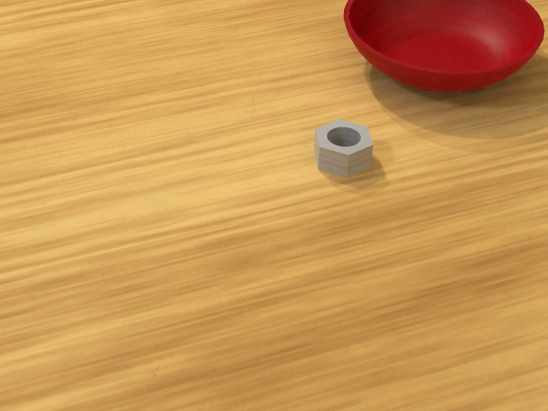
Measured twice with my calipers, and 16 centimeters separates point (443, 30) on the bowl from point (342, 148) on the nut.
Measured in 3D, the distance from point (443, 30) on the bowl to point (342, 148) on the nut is 16 centimeters.
